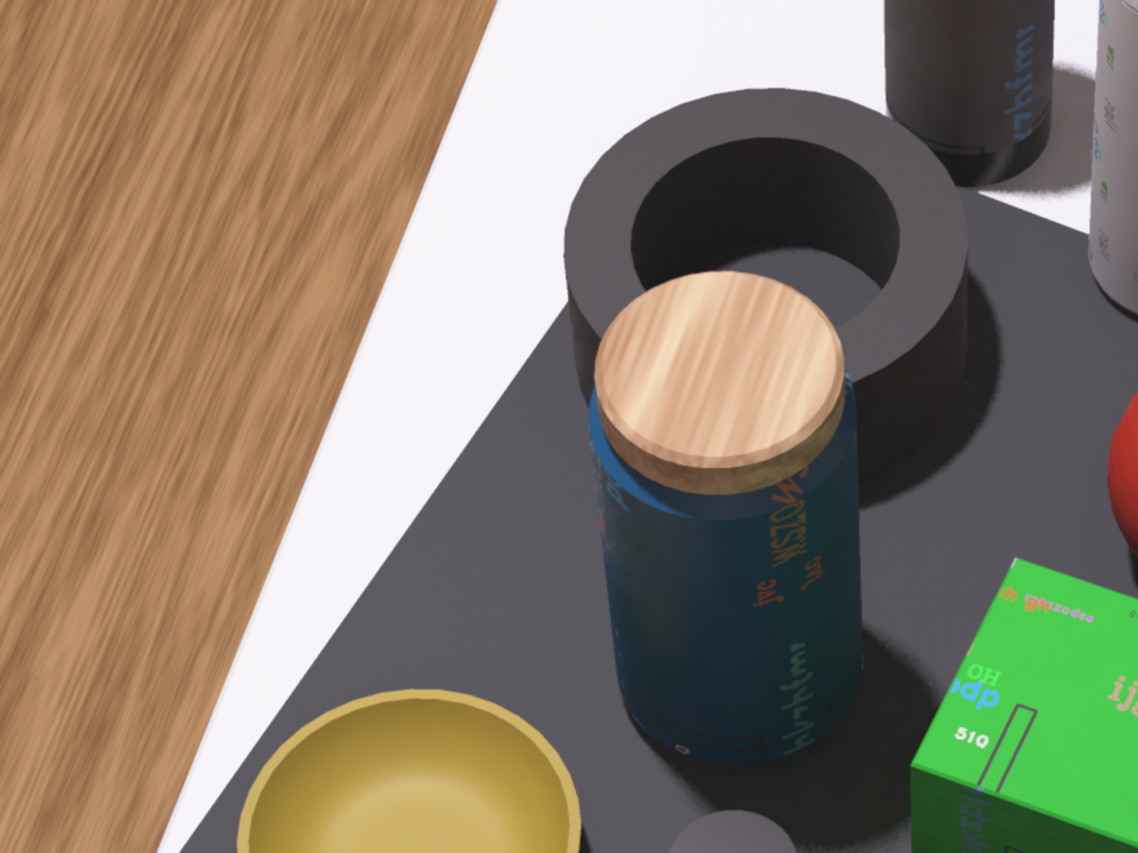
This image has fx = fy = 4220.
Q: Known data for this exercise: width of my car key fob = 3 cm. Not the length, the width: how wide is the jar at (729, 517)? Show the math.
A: Depth ≈ 107.4 cm
Endpoints: (600, 521), (859, 514)
Apparent span = √((859 - 600)² + (521 - 514)²) = 259 px
Actual span = depth × apparent span / focal length = 107.4 × 259 / 4220 = 6.6 cm
